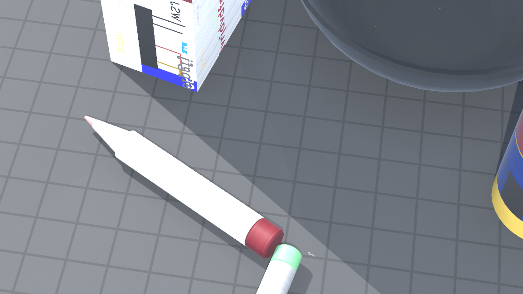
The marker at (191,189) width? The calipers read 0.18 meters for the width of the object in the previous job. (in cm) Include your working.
Distance from the camera ≈ 54.9 cm
Opposite edges: (172, 195), (190, 168)
Span in the image = √((190 − 172)² + (195 − 168)²) = 32 px
Focal length ≈ 990 px
Actual span = distance from the camera × span in the image ÷ focal length = 54.9 × 32 ÷ 990 = 1.8 cm
